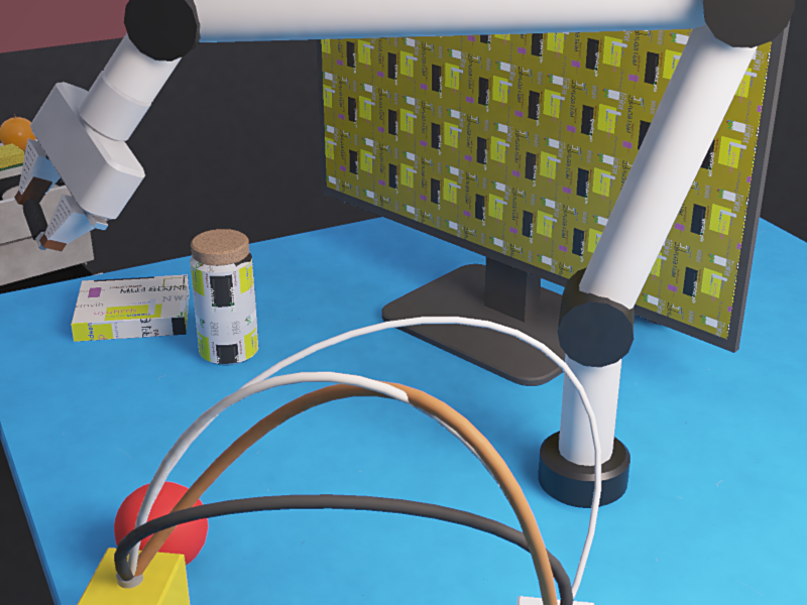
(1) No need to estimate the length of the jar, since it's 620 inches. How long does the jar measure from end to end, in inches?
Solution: I think there's been a mix-up: it looks like 5.4 inches, not 620 inches.
